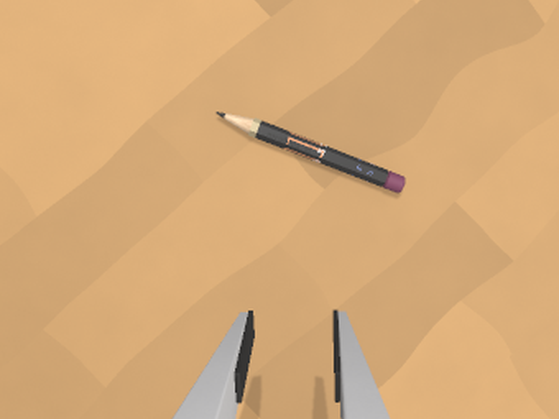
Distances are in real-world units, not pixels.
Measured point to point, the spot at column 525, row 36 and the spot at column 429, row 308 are 5.9 inches apart.
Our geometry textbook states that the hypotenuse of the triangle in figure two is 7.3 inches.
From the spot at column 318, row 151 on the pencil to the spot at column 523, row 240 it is 4.7 inches.
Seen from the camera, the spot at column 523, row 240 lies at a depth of 10.8 inches.
